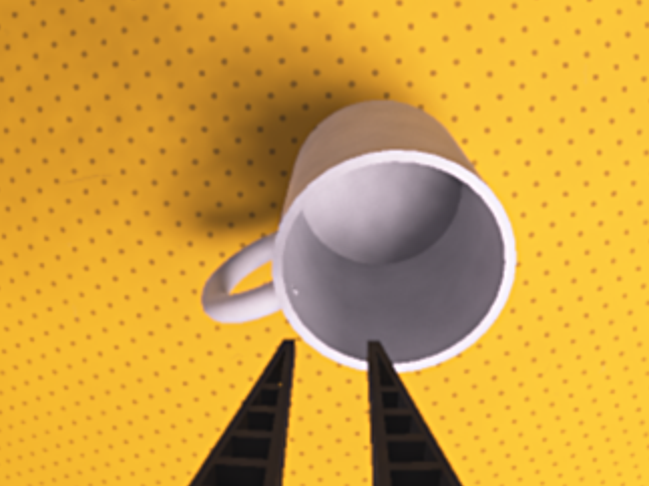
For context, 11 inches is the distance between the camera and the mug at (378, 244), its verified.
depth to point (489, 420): 12.6 inches
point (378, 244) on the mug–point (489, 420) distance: 4.6 inches
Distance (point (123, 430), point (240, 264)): 5.6 inches
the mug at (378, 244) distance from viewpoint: 11 inches
